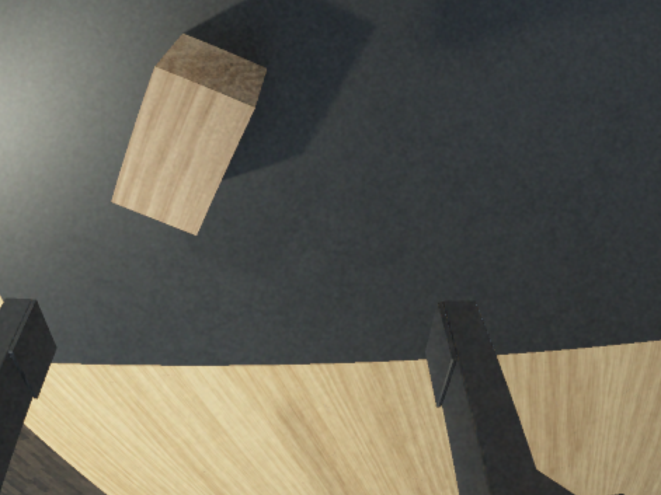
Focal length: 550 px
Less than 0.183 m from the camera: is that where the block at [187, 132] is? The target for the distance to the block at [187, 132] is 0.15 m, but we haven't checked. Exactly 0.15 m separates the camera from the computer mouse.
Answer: Yes
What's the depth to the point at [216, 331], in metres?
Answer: 0.246 m
